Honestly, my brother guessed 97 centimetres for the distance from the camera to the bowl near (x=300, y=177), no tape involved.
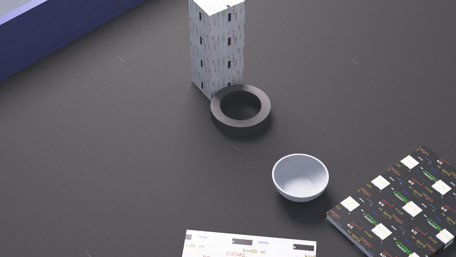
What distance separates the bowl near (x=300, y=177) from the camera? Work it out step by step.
Actual size ≈ 9.4 cm
Opposite edges: (272, 177), (328, 177)
Size in the image = 328 - 272 = 56 px
Focal length ≈ 800 px
Depth = focal length · actual size / size in the image = 800 · 9.4 / 56 = 134.3 cm
